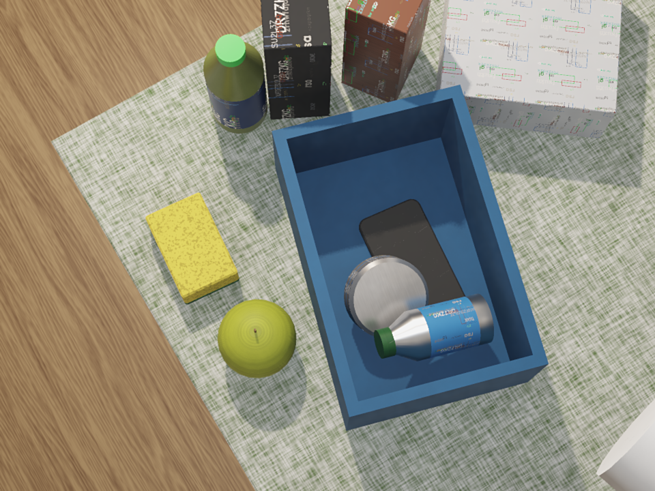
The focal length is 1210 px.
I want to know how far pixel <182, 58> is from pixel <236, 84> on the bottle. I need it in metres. 0.954 metres.
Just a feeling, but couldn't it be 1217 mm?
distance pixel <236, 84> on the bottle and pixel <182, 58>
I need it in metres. 0.954 metres.
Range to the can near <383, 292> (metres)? 1.244 metres.
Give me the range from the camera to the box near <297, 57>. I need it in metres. 1.197 metres.
